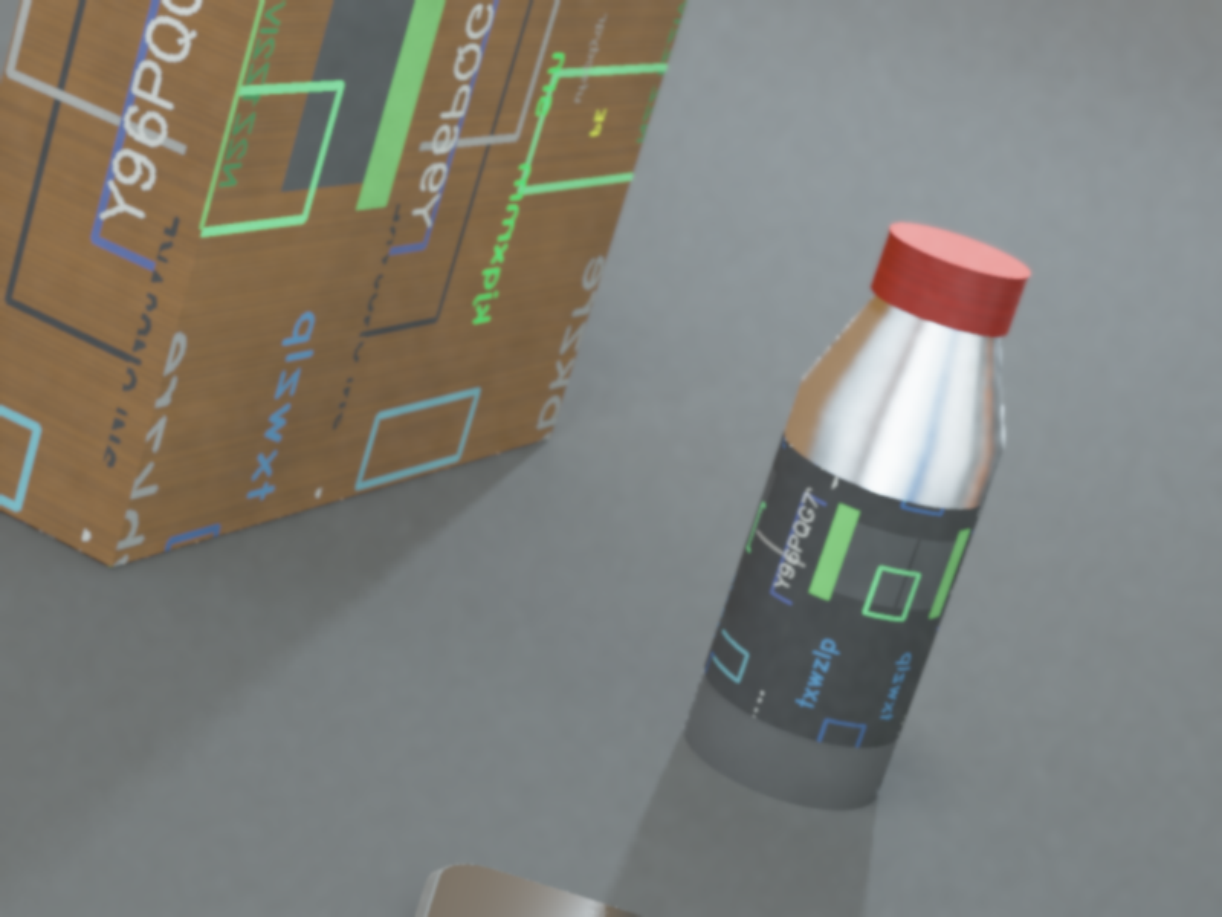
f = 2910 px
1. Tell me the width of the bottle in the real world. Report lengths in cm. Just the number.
4.3
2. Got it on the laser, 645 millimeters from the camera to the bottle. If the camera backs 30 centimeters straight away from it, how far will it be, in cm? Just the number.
94.5
